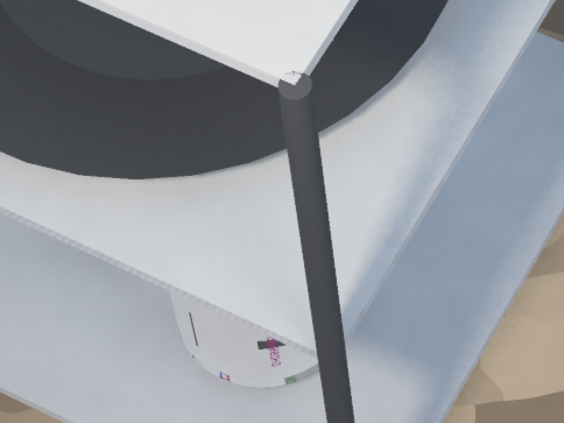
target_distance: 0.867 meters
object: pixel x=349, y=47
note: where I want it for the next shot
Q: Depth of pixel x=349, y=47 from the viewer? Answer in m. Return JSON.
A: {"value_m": 1.075}
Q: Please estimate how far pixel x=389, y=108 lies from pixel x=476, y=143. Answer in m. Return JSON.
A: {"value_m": 0.209}
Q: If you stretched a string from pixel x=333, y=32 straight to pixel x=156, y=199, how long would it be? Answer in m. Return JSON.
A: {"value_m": 0.201}
